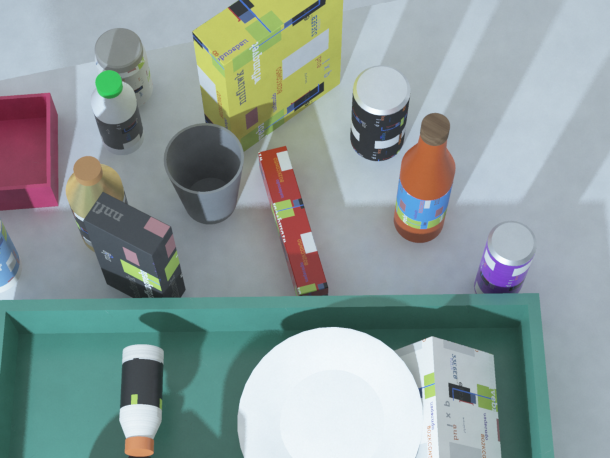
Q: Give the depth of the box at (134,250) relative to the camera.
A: about 1.36 meters
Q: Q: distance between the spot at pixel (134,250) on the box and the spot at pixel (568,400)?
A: about 0.51 meters
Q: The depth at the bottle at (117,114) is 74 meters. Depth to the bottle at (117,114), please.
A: It looks closer to 1.51 meters, so I'd double-check that 74 meters.
